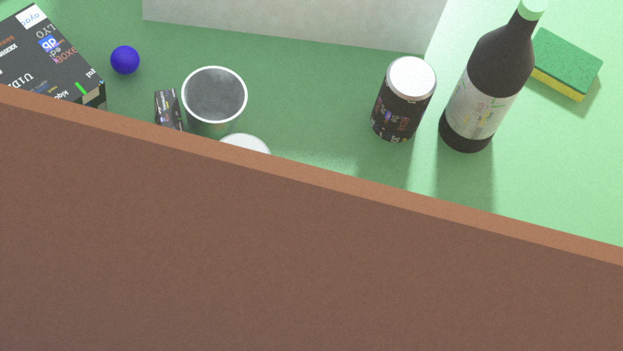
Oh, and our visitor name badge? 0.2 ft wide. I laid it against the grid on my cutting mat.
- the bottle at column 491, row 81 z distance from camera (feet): 4.2
